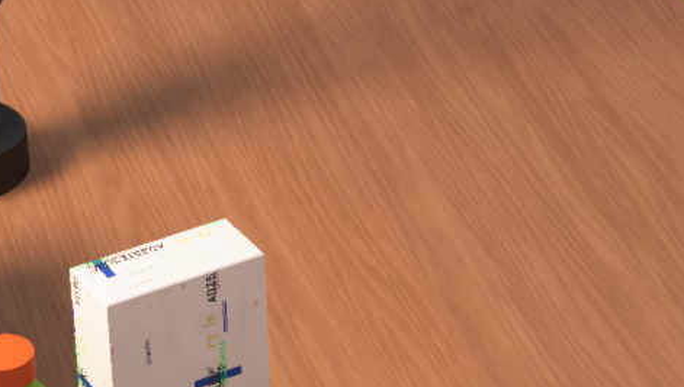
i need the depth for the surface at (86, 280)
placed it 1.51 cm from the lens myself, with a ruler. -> About 1.51 m, going by the photo. Is 1.51 cm a typo?
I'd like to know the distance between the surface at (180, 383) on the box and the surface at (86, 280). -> 0.07 m
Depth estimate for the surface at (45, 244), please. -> 1.86 m
